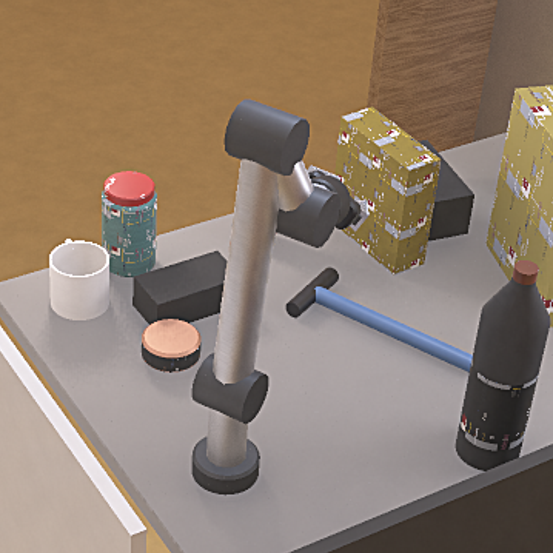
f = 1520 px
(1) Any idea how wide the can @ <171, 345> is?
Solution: roughly 0.08 m
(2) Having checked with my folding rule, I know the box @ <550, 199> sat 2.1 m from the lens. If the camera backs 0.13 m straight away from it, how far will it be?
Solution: 2.23 m
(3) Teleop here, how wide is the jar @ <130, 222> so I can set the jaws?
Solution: roughly 0.08 m
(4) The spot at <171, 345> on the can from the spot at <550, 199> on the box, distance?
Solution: roughly 0.56 m
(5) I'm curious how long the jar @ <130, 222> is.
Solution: roughly 0.15 m
